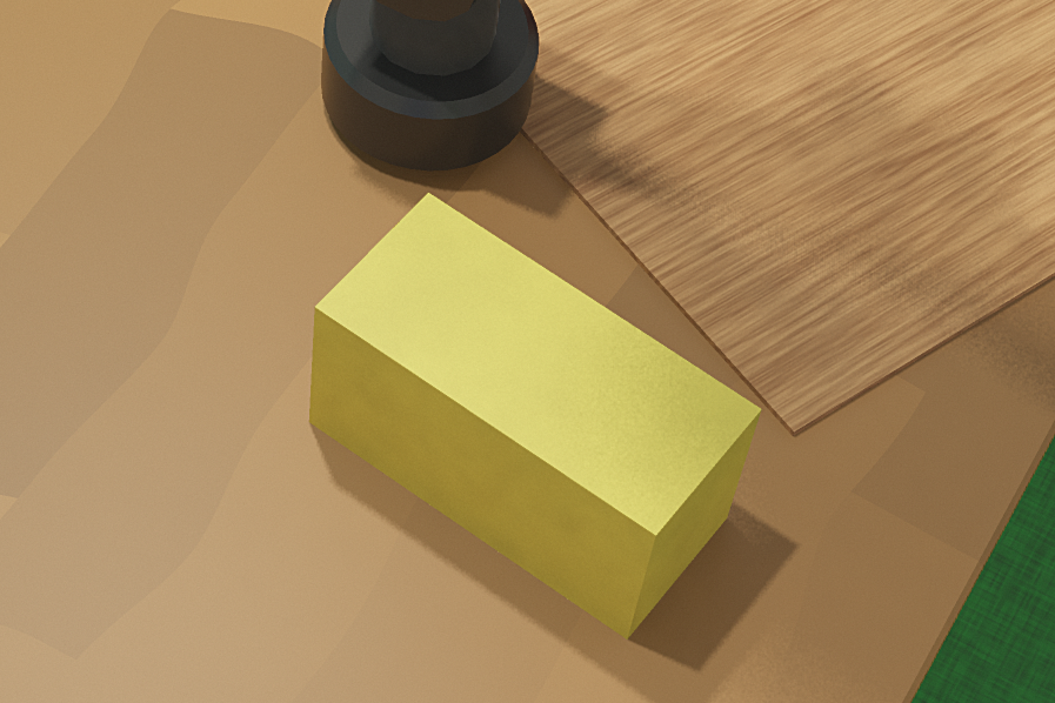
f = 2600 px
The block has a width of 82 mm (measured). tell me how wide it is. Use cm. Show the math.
Physical span ≈ 8.2 cm (given)
So the width is 8.2 cm.
